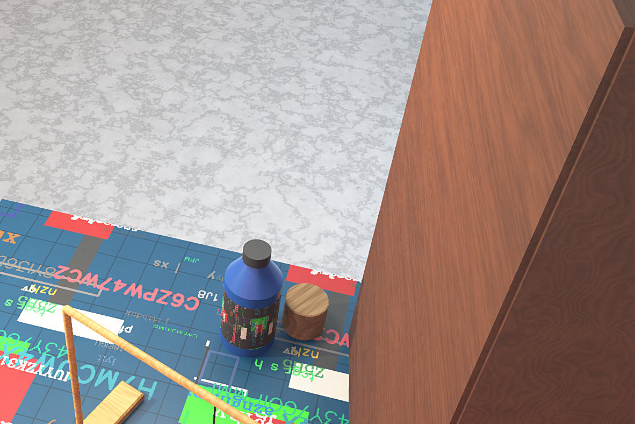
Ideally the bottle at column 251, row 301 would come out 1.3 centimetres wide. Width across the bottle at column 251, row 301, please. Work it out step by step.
Depth ≈ 87.4 cm
Opposite edges: (223, 295), (280, 301)
Size in the image = √((280 - 223)² + (301 - 295)²) = 57 px
Focal length ≈ 820 px
Real size = depth × size in the image / focal length = 87.4 × 57 / 820 = 6.1 cm
